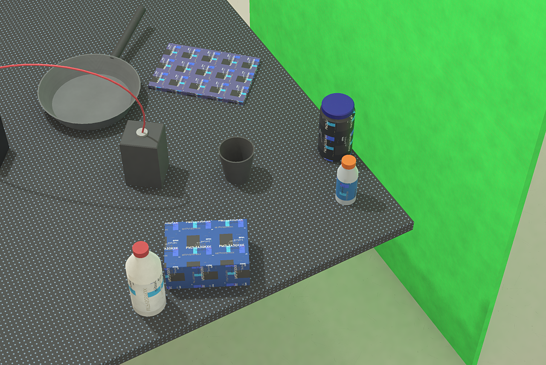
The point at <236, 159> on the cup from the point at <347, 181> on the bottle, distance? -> 0.27 m.
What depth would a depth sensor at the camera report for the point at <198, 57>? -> 2.43 m.
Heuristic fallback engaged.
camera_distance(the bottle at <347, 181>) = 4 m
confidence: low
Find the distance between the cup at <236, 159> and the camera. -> 2.19 m.
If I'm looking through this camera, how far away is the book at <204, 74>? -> 2.39 m.
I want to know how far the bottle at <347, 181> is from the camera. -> 2.07 m.
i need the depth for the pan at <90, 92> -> 2.36 m.
